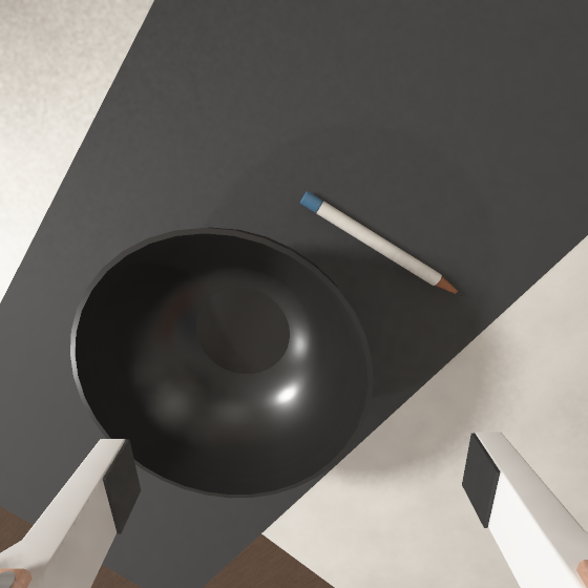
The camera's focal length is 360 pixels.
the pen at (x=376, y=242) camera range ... 0.252 meters
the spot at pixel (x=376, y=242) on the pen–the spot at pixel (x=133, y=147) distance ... 0.181 meters
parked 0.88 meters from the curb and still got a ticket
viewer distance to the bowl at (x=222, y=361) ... 0.299 meters
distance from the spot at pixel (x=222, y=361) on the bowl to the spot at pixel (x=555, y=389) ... 0.267 meters
